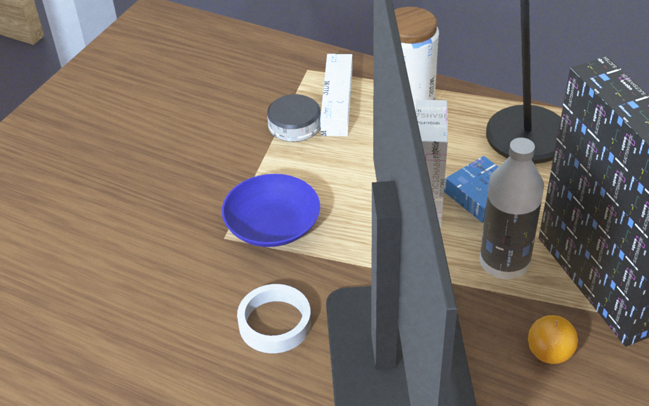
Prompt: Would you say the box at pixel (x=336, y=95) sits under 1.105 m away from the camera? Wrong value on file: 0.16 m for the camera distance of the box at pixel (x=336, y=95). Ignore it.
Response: No

